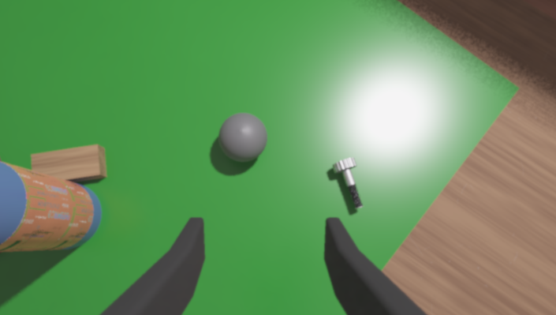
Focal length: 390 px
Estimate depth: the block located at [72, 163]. 321 mm
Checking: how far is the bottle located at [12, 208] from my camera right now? 216 mm
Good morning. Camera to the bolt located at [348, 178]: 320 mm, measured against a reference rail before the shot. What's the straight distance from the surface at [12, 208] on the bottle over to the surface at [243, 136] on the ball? 153 mm
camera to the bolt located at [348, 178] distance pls 320 mm
